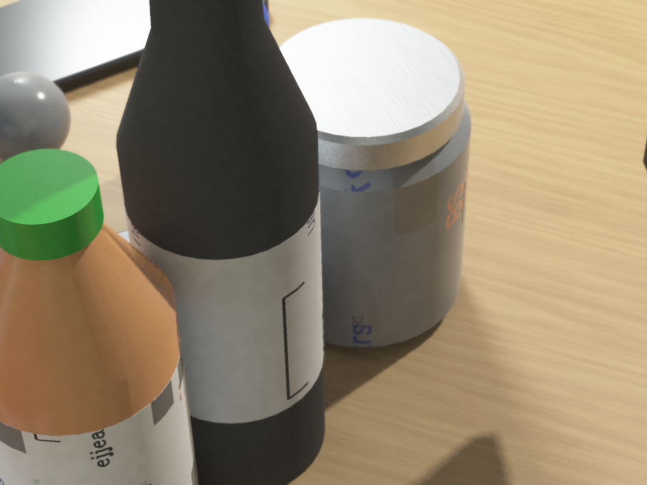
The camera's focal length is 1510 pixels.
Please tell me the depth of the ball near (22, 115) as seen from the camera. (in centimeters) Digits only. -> 62.3
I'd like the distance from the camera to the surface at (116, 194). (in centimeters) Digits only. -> 63.7
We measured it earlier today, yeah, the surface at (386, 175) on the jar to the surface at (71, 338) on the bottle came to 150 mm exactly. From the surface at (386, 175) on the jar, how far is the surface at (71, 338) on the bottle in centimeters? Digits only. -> 15
